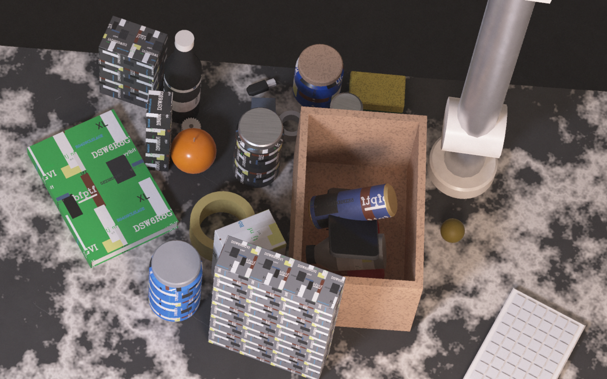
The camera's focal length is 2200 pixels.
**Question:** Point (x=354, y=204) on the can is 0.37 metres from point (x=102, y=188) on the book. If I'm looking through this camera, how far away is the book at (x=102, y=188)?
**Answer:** 3.13 metres

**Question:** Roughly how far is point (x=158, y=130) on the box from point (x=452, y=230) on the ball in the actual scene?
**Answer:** 0.44 metres

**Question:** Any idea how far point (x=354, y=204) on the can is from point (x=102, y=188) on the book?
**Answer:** 0.37 metres

